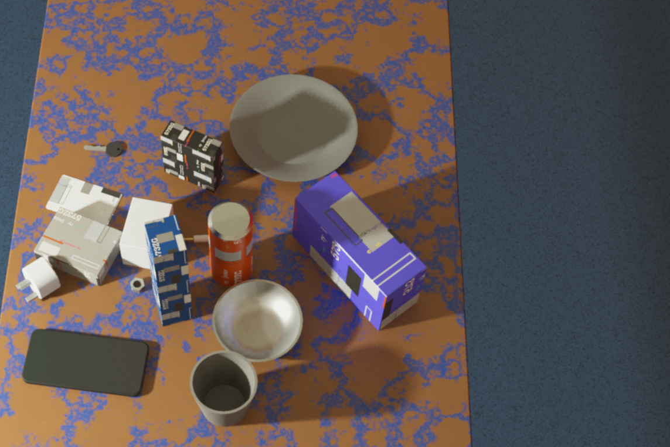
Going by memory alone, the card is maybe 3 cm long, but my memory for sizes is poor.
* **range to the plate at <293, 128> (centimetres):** 164
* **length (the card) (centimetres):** 8
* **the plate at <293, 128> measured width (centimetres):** 17
